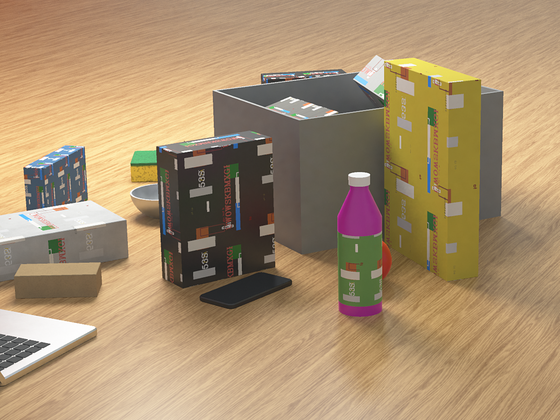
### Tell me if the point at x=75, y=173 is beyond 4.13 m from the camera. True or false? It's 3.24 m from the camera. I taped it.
False

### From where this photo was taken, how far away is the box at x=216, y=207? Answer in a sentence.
Seen from the camera, the box at x=216, y=207 lies at a depth of 2.68 m.

